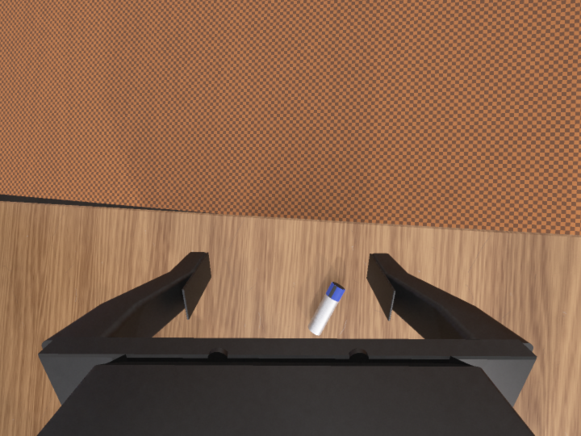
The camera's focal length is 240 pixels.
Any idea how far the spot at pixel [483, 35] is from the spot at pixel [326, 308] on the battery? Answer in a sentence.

It comes to 1470 millimeters.

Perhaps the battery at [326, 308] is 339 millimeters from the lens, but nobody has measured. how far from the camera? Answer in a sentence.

The camera is 227 millimeters from the battery at [326, 308].

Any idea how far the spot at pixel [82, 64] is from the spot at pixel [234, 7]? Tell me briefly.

Around 979 millimeters.

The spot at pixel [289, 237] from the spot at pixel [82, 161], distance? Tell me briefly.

roughly 1743 millimeters

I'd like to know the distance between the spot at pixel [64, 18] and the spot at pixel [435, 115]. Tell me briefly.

2208 millimeters or so.

